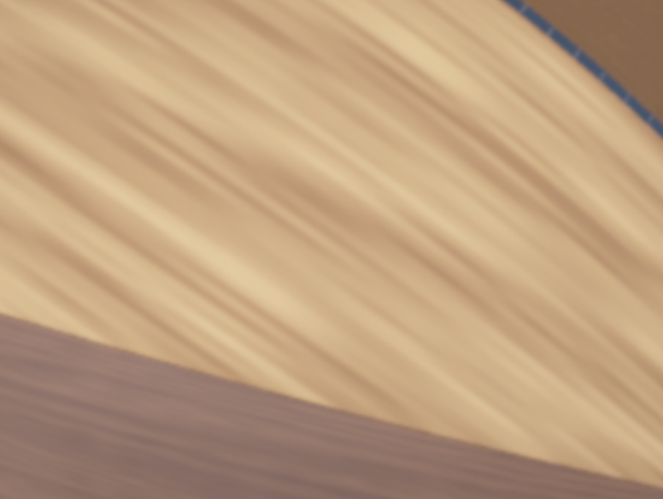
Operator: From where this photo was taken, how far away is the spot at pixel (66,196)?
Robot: About 4.9 inches.
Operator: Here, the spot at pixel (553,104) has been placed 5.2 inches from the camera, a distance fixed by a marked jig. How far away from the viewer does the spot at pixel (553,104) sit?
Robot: 5.2 inches, going by the figure you gave.
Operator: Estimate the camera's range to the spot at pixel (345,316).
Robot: That's 5.1 inches.
